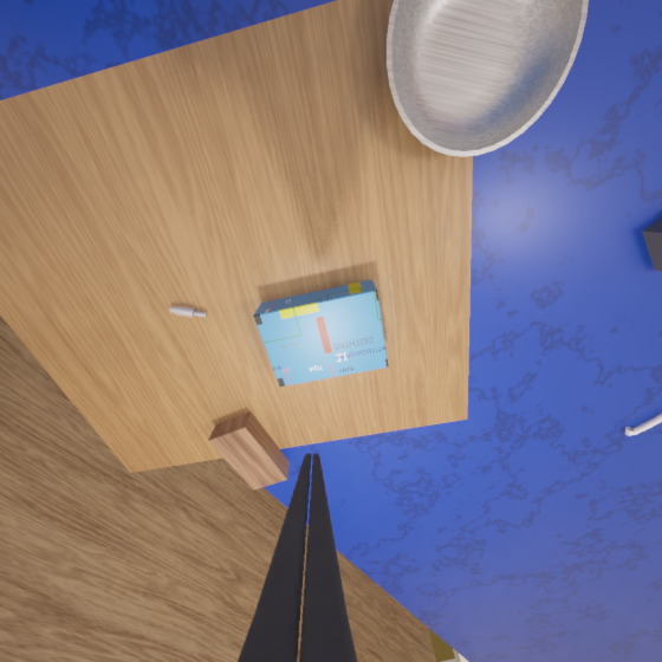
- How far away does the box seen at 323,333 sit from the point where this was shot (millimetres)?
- 227 millimetres
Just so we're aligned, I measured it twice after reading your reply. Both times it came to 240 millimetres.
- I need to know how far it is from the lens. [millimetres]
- 240 millimetres
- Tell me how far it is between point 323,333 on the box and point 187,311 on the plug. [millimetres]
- 133 millimetres
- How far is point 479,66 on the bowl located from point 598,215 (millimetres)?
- 160 millimetres
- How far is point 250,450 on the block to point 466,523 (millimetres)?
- 376 millimetres
